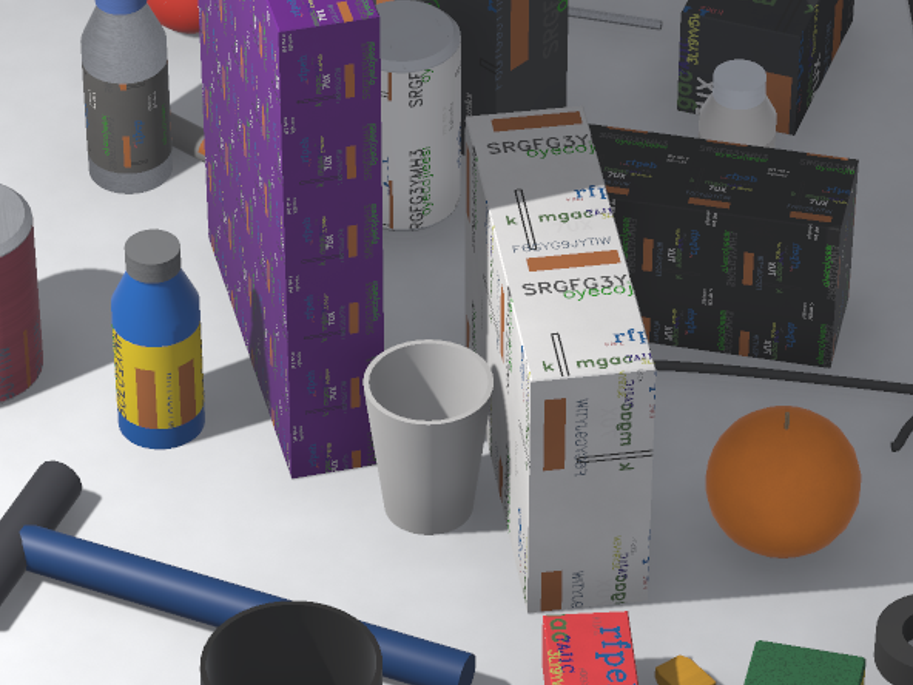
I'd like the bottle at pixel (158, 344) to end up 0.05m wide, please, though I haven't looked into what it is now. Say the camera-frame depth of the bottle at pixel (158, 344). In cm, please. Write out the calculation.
Real size ≈ 4.7 cm
Edges: (112, 341), (200, 337)
Size in pixels = √((200 - 112)² + (341 - 337)²) = 88 px
Focal length ≈ 4860 px
Depth = focal length · real size / size in pixels = 4860 · 4.7 / 88 = 259.6 cm
